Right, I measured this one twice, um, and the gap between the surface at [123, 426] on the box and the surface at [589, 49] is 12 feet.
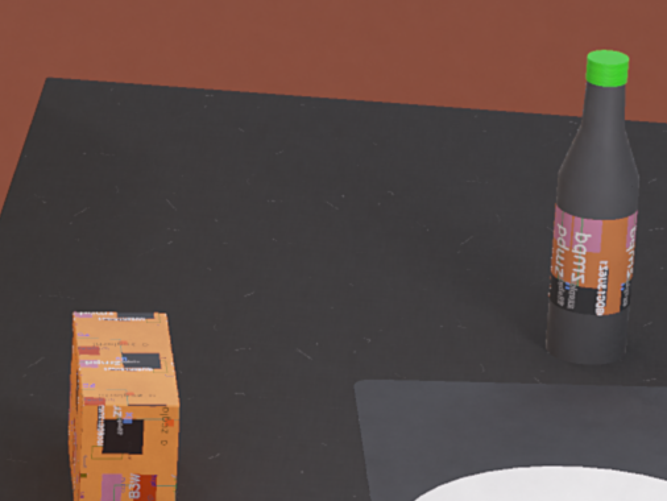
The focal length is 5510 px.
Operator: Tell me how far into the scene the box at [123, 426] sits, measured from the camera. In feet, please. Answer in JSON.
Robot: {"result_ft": 14.6}
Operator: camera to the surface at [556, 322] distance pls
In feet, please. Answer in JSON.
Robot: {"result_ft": 16}
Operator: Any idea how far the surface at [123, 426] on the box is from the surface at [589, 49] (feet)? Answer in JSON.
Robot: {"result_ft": 12}
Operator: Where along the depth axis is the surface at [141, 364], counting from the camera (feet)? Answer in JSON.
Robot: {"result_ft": 14.8}
